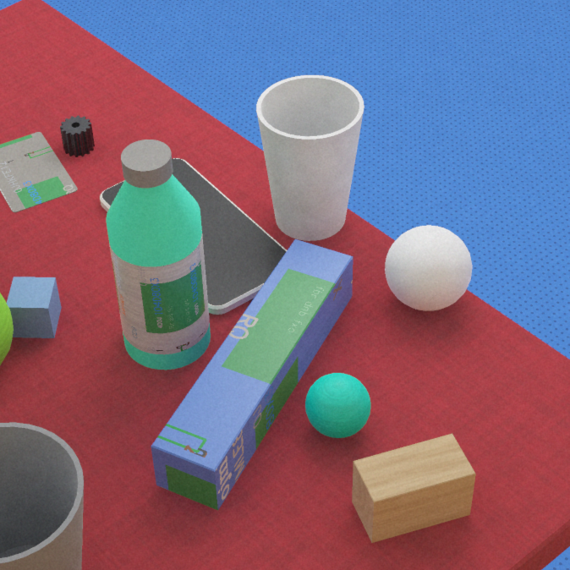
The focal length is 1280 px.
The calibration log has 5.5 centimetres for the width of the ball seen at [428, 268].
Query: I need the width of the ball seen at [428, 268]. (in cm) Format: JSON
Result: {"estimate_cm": 5.5}
